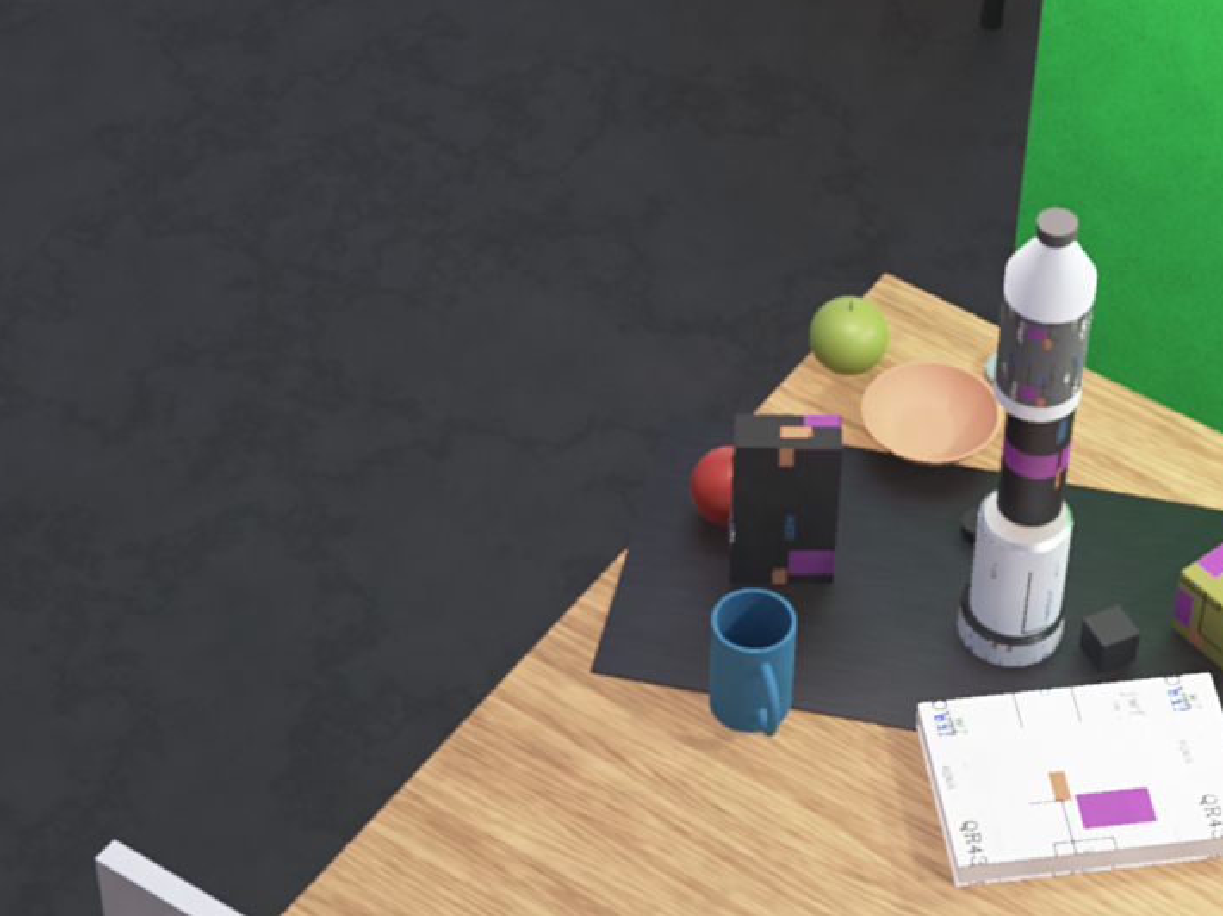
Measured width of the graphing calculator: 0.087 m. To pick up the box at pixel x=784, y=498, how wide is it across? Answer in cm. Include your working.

Distance ≈ 310.2 cm
Opposite edges: (731, 499), (838, 499)
Span in the image = 838 − 731 = 107 px
Focal length ≈ 3840 px
Actual span = distance × span in the image ÷ focal length = 310.2 × 107 ÷ 3840 = 8.6 cm
